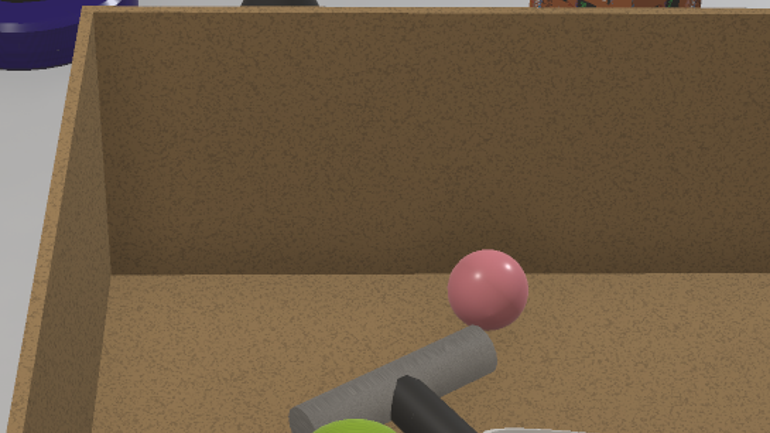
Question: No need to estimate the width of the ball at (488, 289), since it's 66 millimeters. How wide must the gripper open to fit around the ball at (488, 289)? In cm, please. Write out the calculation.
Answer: Real size = 6.6 cm (as stated)
So the width is 6.6 cm.
